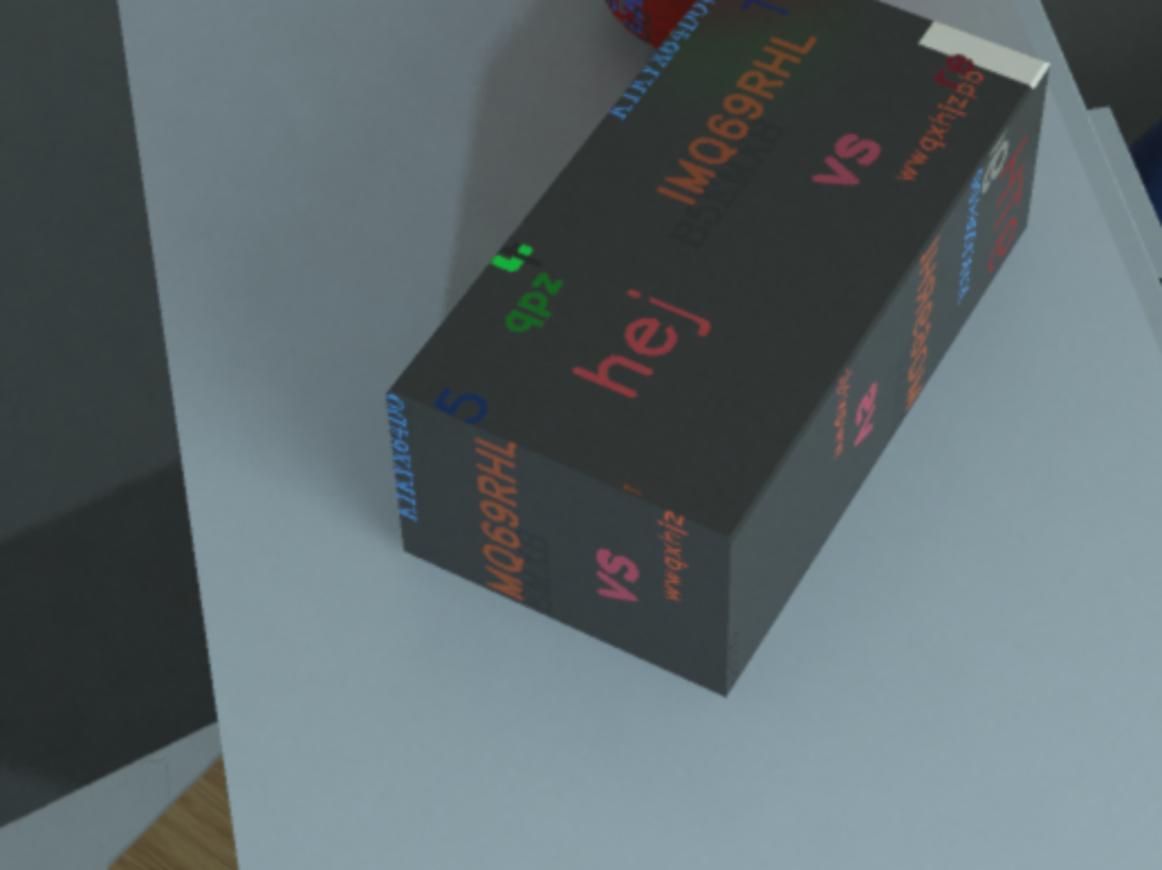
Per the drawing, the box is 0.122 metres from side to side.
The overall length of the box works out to 0.208 metres.
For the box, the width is 0.122 metres.
